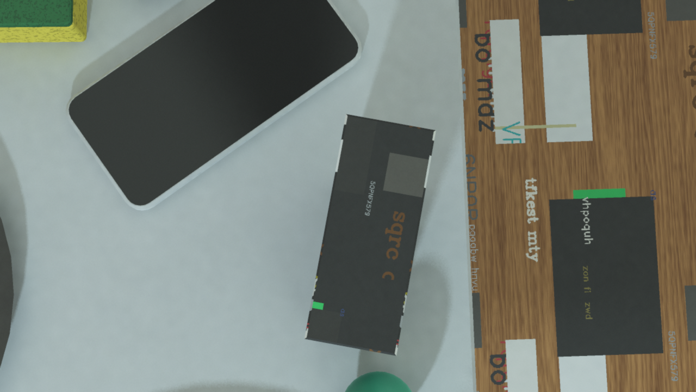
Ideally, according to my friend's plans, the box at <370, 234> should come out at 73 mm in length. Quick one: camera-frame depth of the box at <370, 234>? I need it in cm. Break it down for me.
Real span ≈ 8.9 cm
Edges: (350, 346), (391, 122)
Span in pixels = sqrt((391 - 350)^2 + (346 - 122)^2) = 228 px
Focal length ≈ 1120 px
Distance = focal length * real span / span in pixels = 1120 * 8.9 / 228 = 43.7 cm
